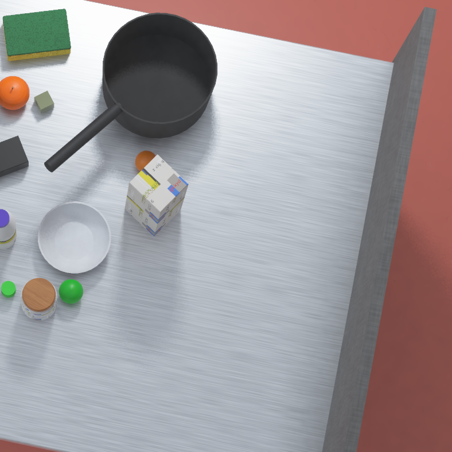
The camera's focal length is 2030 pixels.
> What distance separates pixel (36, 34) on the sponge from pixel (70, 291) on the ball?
Around 0.47 meters.
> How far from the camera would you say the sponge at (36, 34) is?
Around 3.6 meters.
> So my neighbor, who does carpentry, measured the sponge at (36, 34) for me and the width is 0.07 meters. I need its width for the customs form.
0.07 meters.
